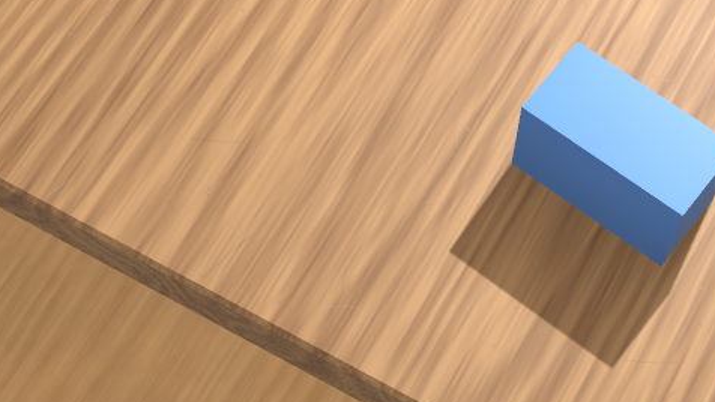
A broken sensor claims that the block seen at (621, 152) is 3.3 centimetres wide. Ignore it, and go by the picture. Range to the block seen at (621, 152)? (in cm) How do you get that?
Actual span ≈ 6.8 cm
Endpoints: (535, 93), (703, 209)
Apparent span = √((703 − 535)² + (209 − 93)²) = 204 px
Focal length ≈ 1590 px
Distance from the camera = focal length × actual span ÷ apparent span = 1590 × 6.8 ÷ 204 = 53.0 cm
